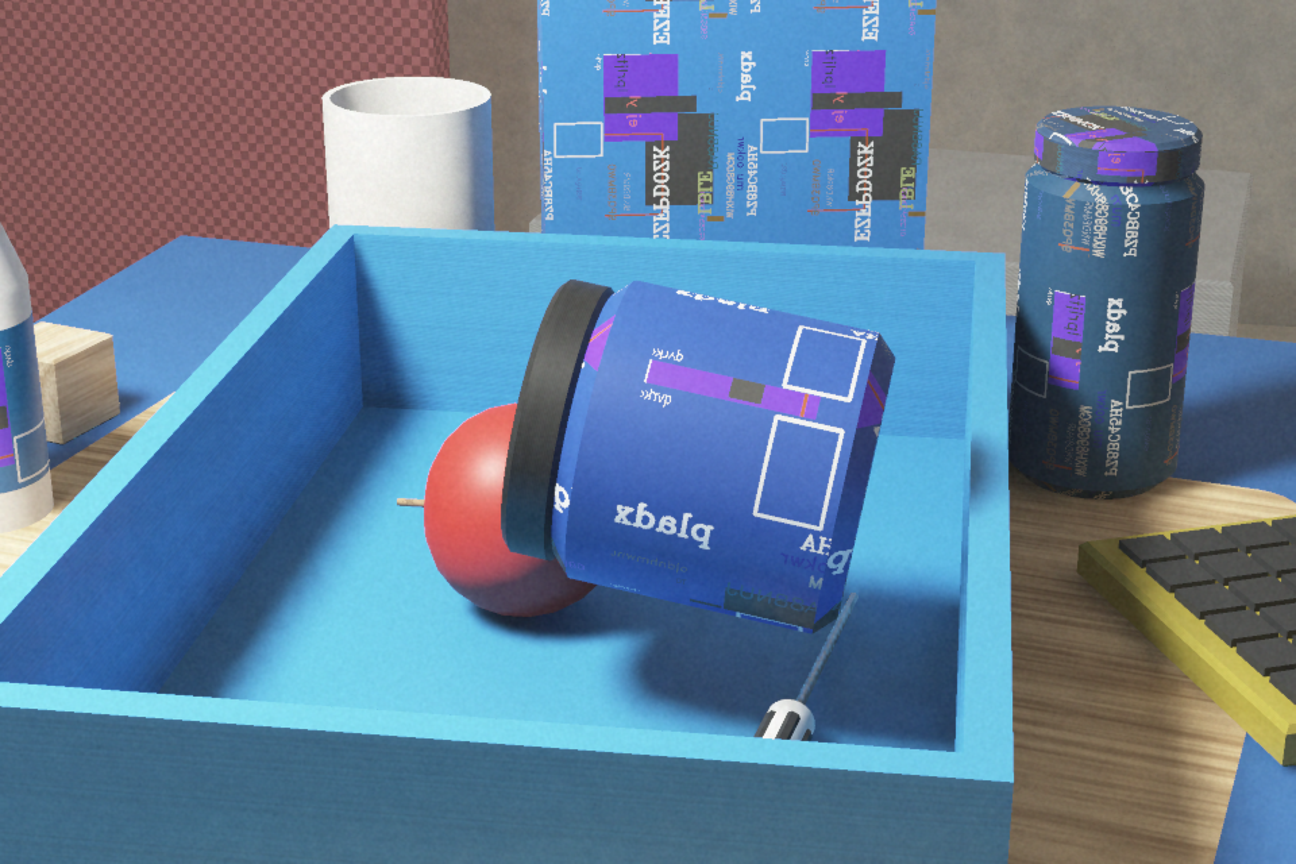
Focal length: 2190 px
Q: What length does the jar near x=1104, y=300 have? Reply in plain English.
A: Approximately 0.14 meters.
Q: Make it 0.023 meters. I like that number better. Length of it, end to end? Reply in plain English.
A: Probably 0.14 meters.
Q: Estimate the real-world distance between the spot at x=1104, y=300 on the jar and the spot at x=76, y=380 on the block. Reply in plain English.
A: Somewhere around 0.389 meters.
